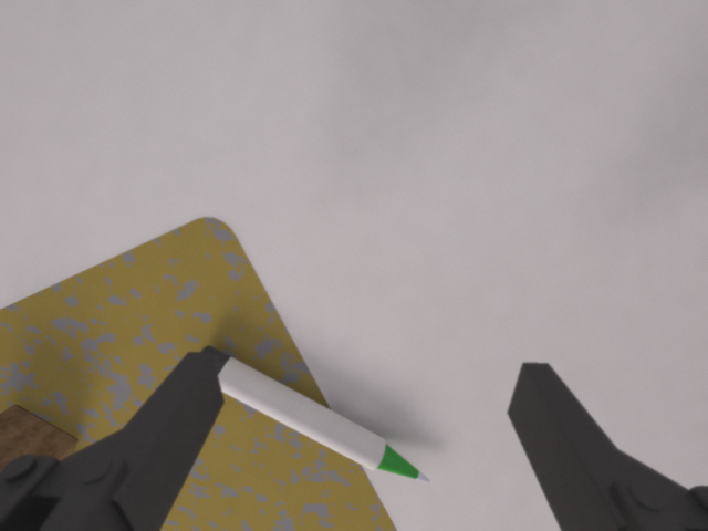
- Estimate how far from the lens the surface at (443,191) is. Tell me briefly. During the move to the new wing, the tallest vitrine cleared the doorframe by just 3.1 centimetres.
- It's roughly 11 centimetres from the lens.
